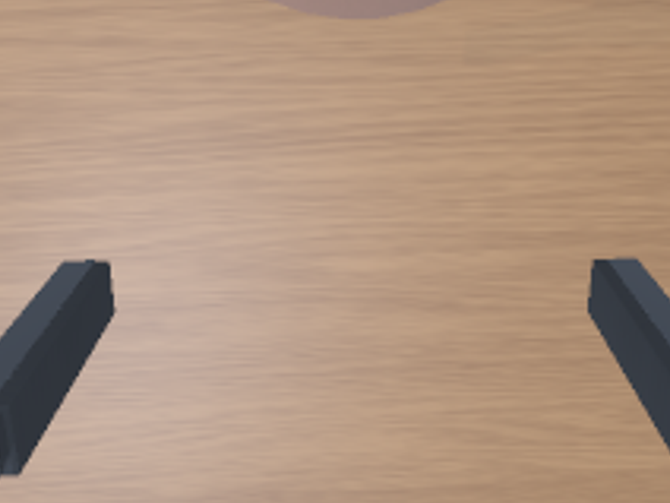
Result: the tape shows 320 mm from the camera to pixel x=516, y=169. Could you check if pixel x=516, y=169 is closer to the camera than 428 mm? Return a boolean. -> true
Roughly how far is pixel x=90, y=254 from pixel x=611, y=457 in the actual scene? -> 266 mm
